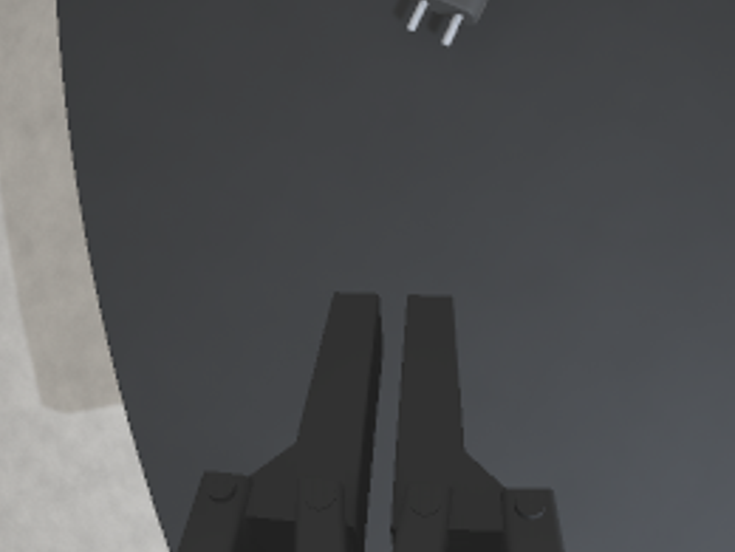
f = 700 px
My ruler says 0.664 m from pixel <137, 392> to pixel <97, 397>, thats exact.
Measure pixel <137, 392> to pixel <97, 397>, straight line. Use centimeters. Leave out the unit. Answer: 66.4
